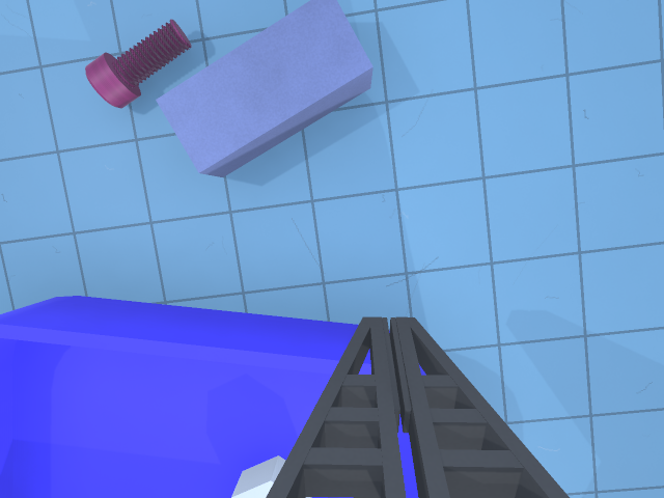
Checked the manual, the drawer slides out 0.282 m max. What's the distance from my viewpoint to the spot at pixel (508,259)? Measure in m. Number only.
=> 0.17
